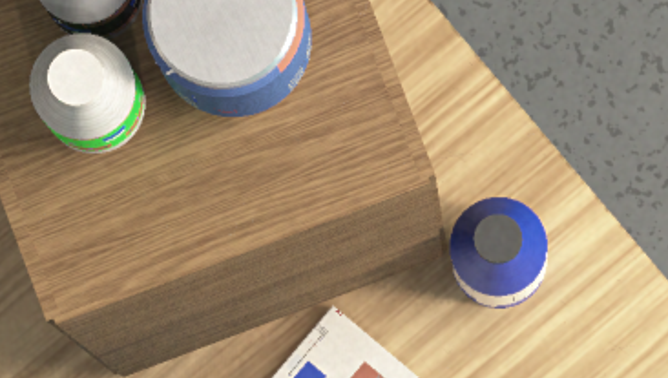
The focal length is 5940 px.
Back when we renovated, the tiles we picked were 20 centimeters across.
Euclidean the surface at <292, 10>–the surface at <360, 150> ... 15 centimeters
